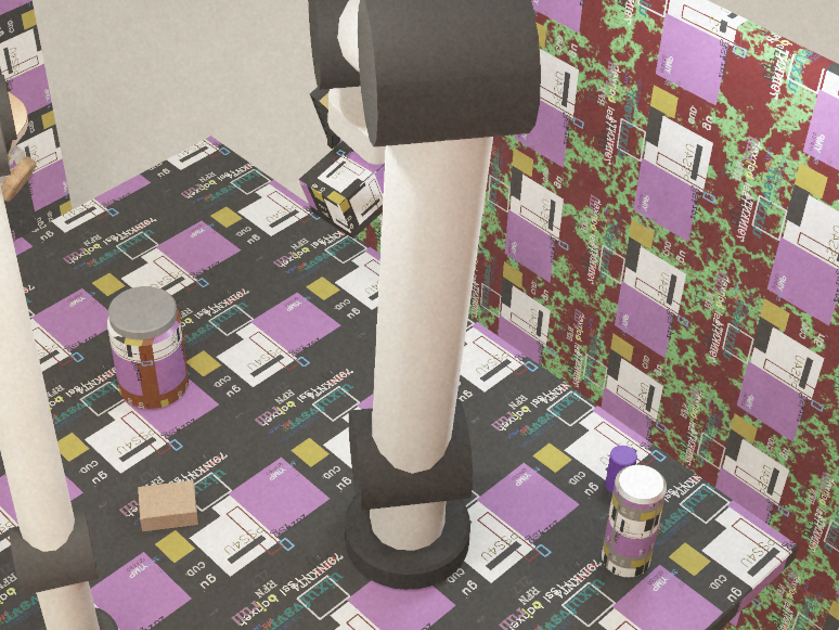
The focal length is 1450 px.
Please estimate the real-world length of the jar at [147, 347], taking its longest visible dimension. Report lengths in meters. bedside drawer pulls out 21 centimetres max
The overall length of the jar at [147, 347] works out to 0.15 m.
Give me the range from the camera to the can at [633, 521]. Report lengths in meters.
The camera sees the can at [633, 521] at a depth of 1.5 m.
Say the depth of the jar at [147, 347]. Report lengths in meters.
The camera sees the jar at [147, 347] at a depth of 1.68 m.
